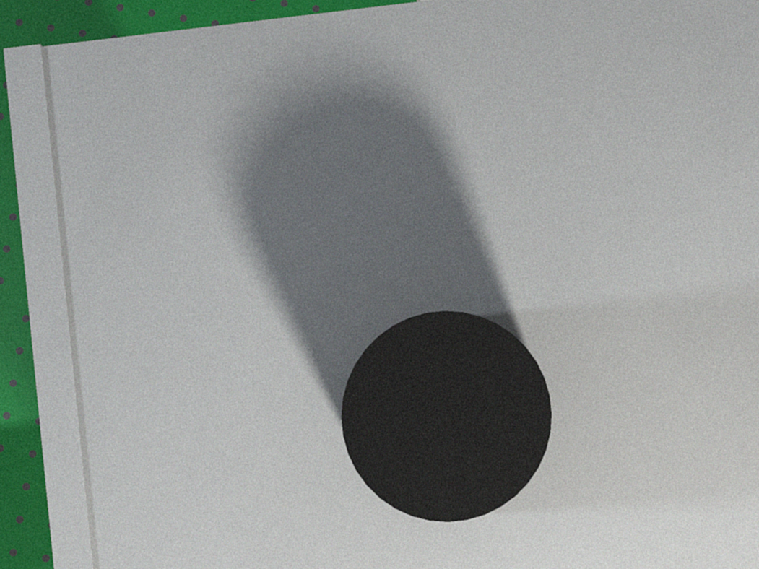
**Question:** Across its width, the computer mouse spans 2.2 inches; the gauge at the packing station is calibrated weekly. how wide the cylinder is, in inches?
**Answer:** 1.8 inches

